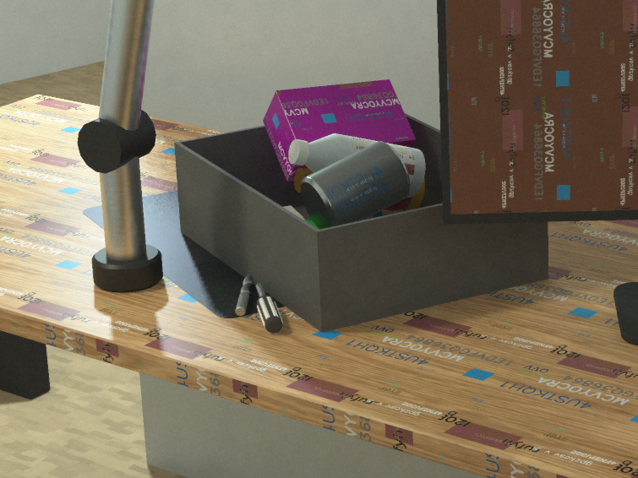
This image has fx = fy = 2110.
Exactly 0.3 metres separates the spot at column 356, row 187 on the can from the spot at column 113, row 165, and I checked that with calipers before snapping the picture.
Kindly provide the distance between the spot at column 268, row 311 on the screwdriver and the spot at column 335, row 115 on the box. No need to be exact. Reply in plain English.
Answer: 0.4 metres
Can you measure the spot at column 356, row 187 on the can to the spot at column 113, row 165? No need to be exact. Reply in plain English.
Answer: Straight line: 0.3 metres.
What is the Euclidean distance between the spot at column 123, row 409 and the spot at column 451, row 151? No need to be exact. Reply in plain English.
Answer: 1.9 metres
